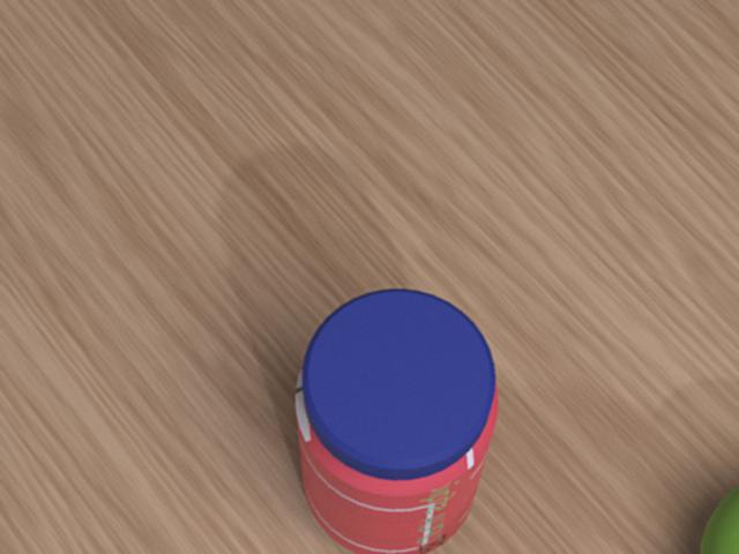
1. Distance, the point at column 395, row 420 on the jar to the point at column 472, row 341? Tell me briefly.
About 1.4 in apart.
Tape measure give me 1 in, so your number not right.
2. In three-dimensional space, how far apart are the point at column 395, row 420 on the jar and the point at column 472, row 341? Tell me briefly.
It comes to 1 in.
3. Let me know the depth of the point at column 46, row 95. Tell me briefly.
Depth: 16.4 in.
